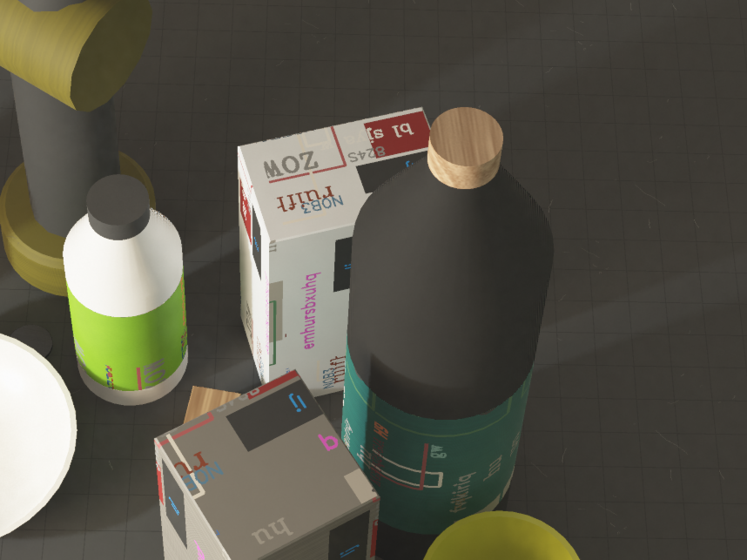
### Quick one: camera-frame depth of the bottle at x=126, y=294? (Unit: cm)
109.1

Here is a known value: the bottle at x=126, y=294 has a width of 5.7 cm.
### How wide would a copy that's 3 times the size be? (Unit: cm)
17.1

